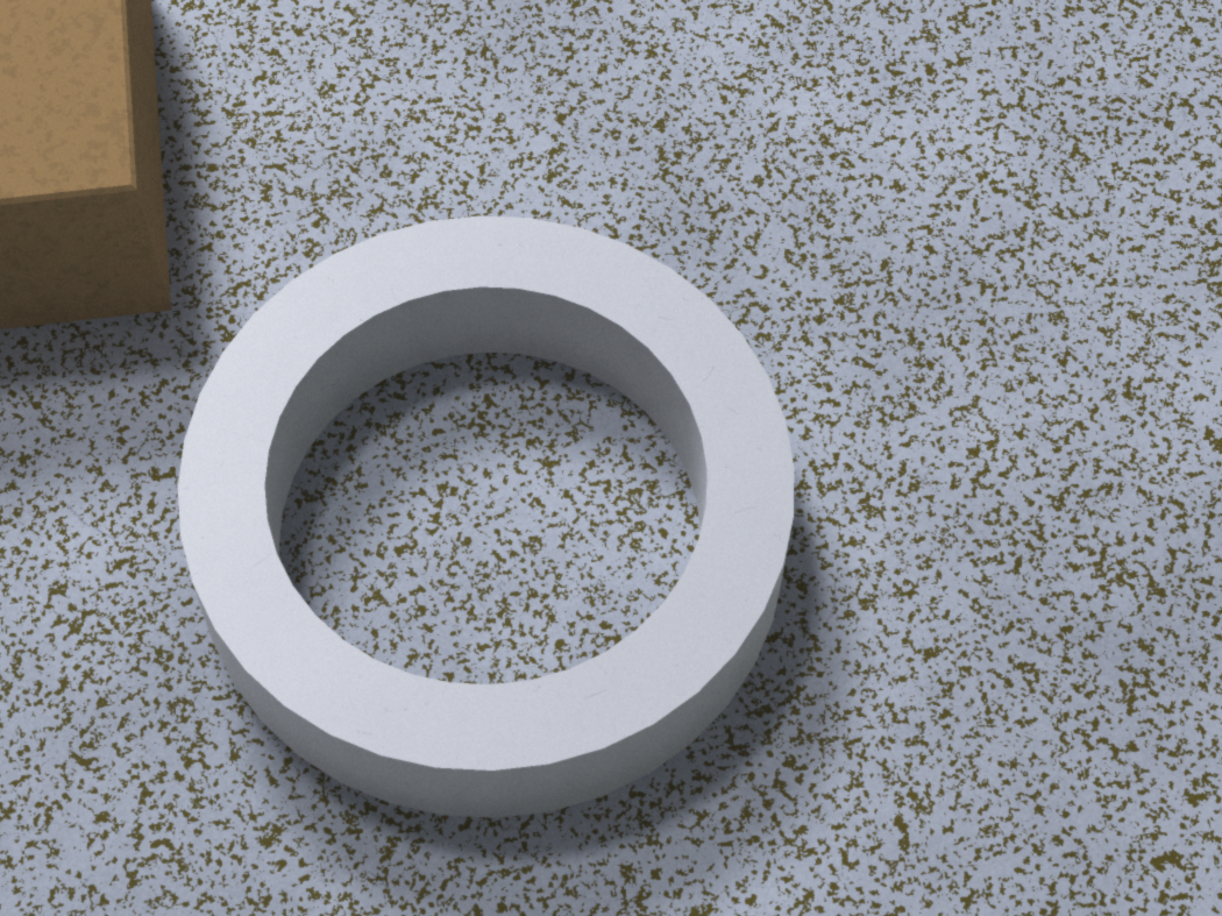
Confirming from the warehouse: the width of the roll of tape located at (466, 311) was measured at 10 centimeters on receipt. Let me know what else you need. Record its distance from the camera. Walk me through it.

True span ≈ 10.0 cm (given)
Endpoints: (196, 592), (788, 438)
Span in the image = √((788 − 196)² + (592 − 438)²) = 612 px
Focal length ≈ 2500 px
Distance = focal length × true span ÷ span in the image = 2500 × 10.0 ÷ 612 = 40.8 cm
